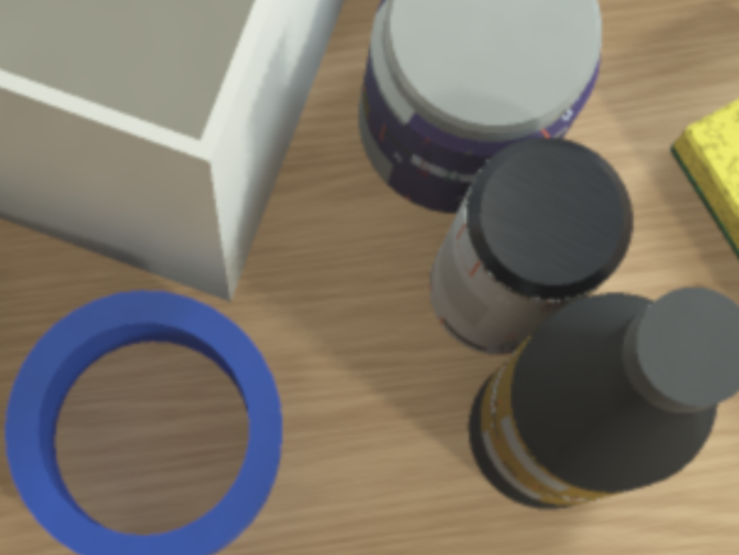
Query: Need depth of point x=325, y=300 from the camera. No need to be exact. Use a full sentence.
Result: Seen from the camera, point x=325, y=300 lies at a depth of 0.65 m.
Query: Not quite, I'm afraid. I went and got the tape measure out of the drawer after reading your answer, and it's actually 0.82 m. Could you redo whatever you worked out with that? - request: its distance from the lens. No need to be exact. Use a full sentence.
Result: The camera is separated from point x=325, y=300 by 0.82 m.
